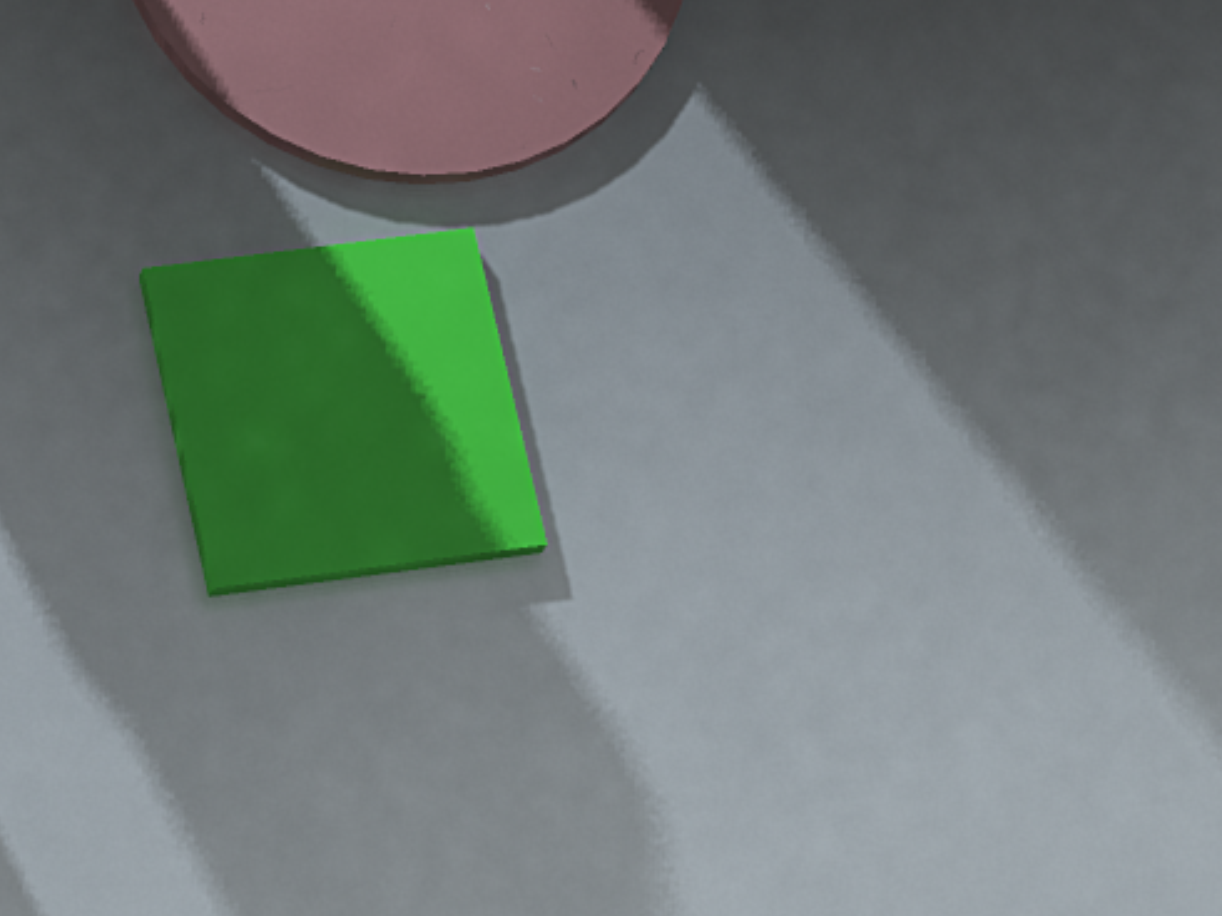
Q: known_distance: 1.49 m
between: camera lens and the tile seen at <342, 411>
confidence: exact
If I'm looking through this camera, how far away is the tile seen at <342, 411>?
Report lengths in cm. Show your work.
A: Distance from the camera = 149.0 cm (as stated)
No estimate is needed, so the answer is 149.0 cm.
